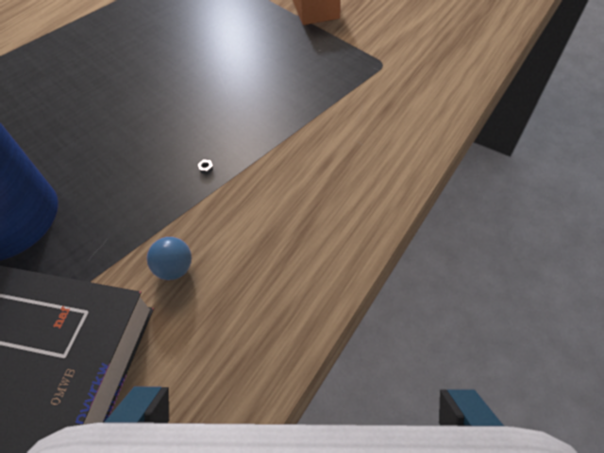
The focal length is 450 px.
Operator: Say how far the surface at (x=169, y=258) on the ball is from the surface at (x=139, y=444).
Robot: About 19.1cm.
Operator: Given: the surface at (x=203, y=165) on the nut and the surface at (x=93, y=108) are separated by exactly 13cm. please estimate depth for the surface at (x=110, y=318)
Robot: The depth is 25.7cm.
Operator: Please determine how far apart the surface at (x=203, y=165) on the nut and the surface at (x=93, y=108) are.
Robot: I'll go with the given 13cm.
